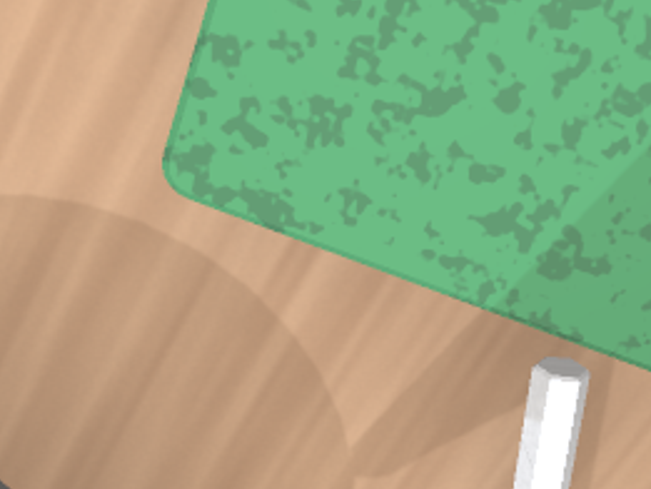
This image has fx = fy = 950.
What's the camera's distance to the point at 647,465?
About 137 mm
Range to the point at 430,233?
About 102 mm
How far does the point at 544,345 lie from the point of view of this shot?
About 133 mm
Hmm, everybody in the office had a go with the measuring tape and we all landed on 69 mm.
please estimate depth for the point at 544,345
69 mm
